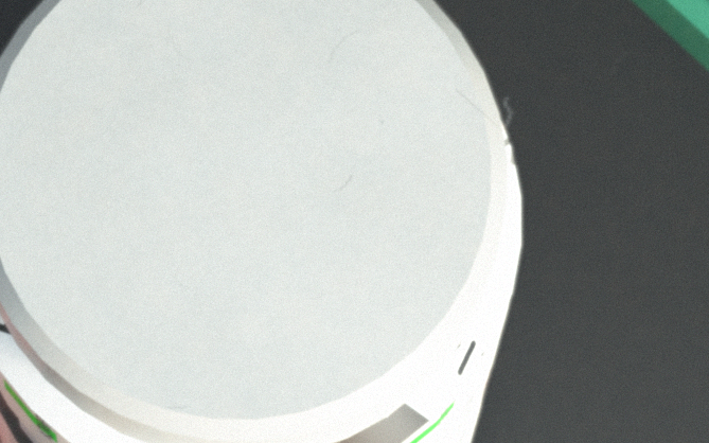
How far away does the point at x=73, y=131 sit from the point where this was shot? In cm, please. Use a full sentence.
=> The distance between the lens and the point at x=73, y=131 is 50.5 cm.
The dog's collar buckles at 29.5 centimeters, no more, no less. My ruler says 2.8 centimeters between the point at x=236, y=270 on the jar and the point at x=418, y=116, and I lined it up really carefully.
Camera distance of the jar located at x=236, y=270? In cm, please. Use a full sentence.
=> The z-distance from the camera to the jar located at x=236, y=270 is 50.6 cm.
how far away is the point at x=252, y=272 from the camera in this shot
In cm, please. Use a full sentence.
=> Relative to the camera, the point at x=252, y=272 sits at a depth of 50.6 cm.
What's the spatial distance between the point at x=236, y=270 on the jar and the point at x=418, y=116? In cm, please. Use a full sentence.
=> The vector from the point at x=236, y=270 on the jar to the point at x=418, y=116 has a length of 2.8 cm.
